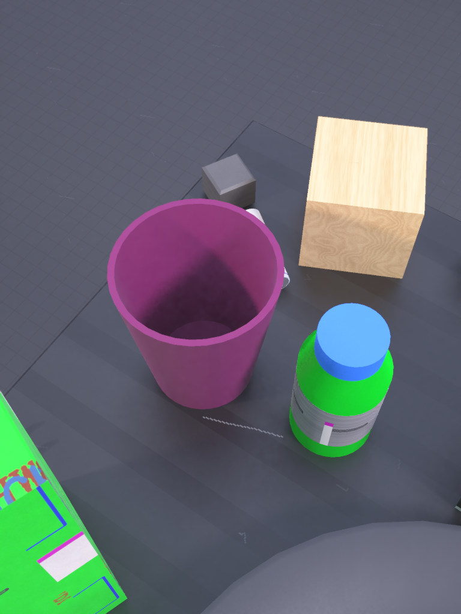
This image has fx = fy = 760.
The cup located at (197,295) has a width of 73 mm.
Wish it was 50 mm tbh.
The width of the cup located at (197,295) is 73 mm.
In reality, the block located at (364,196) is 59 mm wide.
